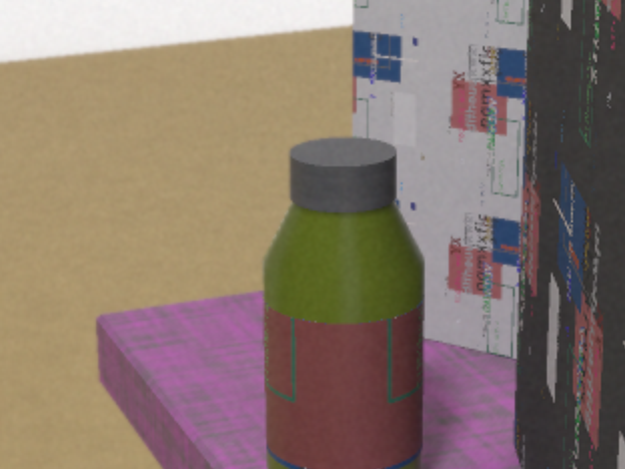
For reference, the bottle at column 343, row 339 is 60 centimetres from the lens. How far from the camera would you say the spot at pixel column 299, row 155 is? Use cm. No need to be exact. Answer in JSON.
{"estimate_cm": 60}
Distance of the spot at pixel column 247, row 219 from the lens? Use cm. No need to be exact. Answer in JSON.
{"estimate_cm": 421}
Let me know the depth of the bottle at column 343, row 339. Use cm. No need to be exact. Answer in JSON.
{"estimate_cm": 60}
